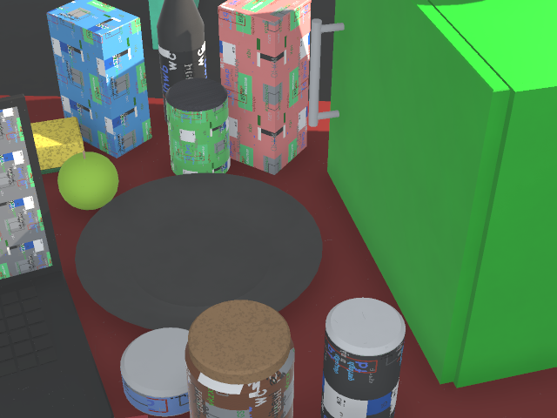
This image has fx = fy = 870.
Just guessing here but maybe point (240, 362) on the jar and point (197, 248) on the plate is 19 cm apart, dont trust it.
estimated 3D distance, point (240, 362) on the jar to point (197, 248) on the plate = 31.9 cm
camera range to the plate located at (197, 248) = 96.8 cm
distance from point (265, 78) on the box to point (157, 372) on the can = 38.5 cm
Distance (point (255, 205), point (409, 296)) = 23.9 cm
